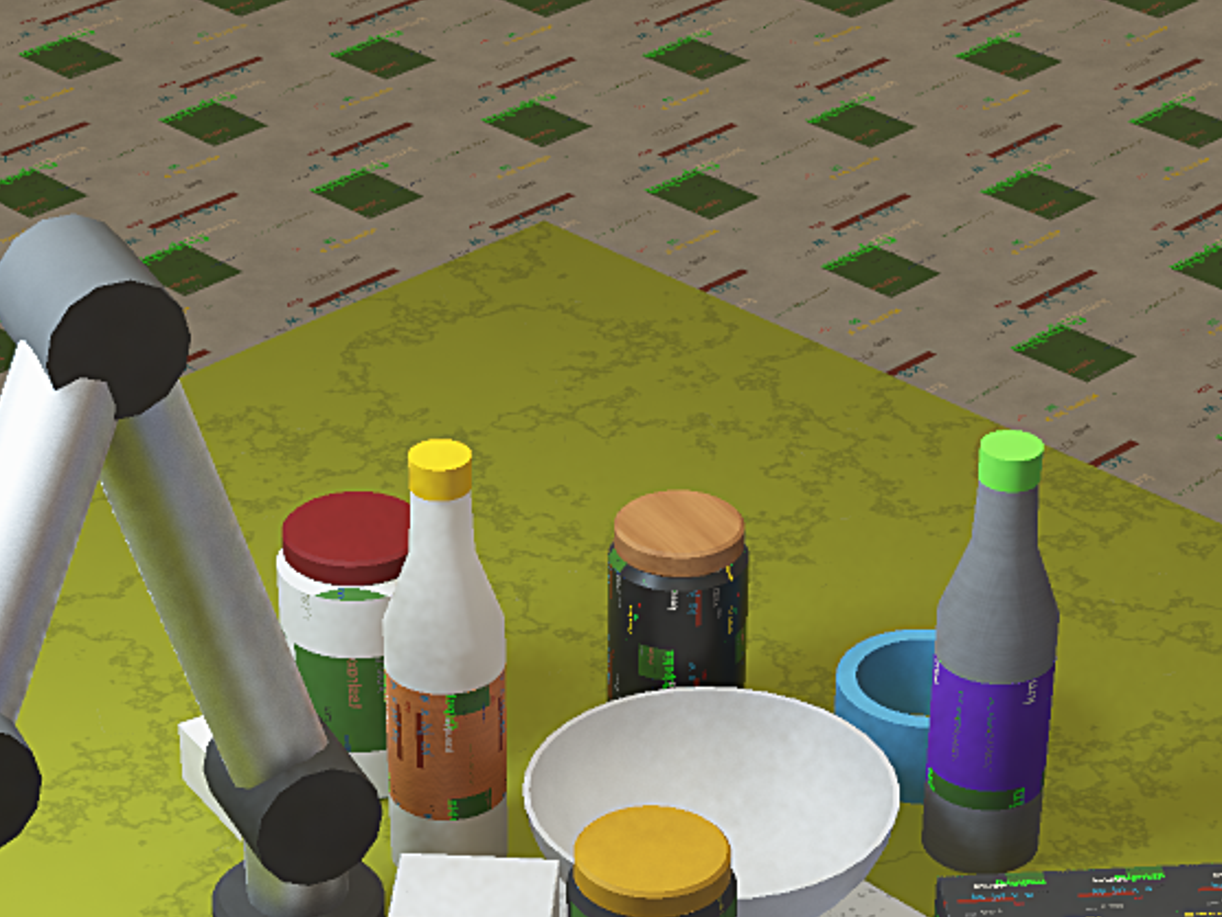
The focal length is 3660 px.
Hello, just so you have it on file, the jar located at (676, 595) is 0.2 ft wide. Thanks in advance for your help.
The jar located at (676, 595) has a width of 0.2 ft.
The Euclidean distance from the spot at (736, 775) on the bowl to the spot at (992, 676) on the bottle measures 0.5 ft.
